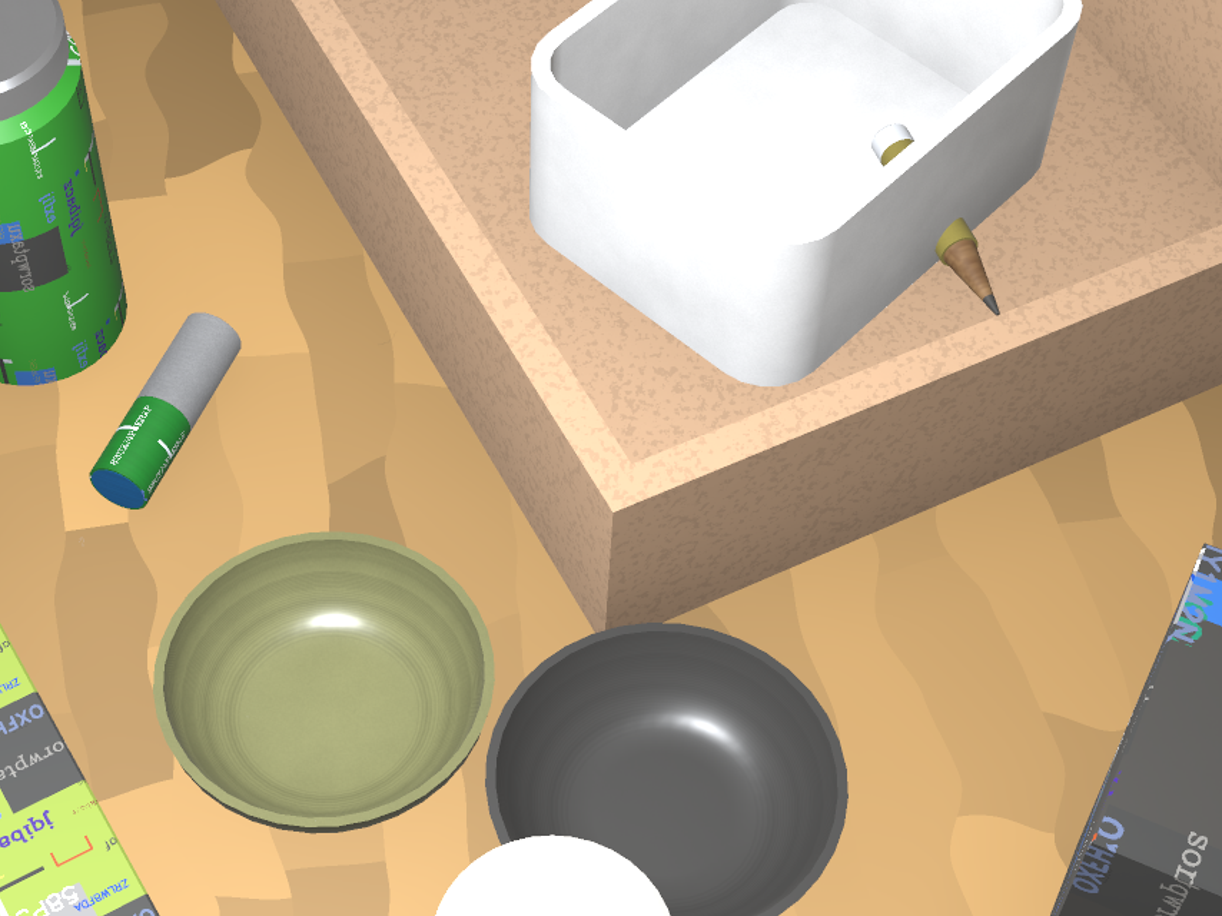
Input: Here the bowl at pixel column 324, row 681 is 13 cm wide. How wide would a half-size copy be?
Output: It works out to 6.5 cm.
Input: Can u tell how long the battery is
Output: 9.3 cm end to end.
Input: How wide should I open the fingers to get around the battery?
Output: 2.6 cm wide.
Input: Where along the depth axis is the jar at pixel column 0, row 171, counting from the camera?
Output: 93.9 cm from the camera.
